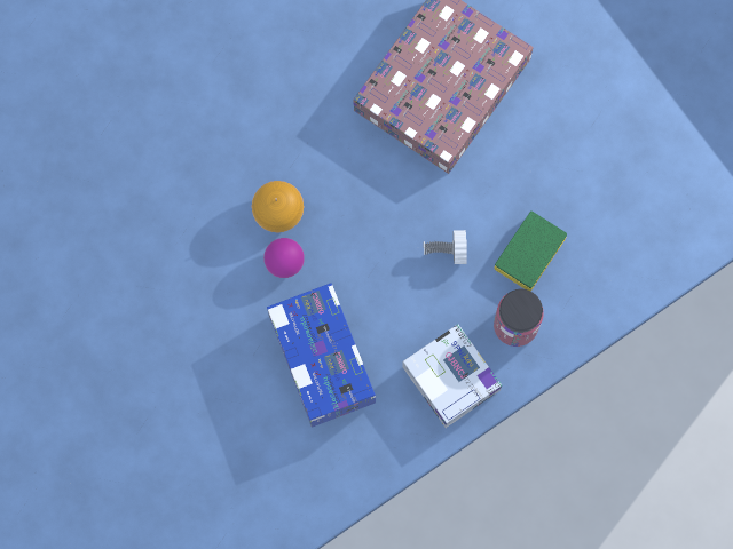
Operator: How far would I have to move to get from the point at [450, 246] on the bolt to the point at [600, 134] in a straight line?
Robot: 0.28 metres
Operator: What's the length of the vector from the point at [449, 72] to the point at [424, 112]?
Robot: 0.07 metres
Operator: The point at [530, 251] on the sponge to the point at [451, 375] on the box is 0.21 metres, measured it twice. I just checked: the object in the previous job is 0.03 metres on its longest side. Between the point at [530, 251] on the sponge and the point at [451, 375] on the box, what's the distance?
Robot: 0.21 metres
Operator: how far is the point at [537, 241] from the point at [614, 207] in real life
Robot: 0.13 metres
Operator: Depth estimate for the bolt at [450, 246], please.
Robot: 2.77 metres
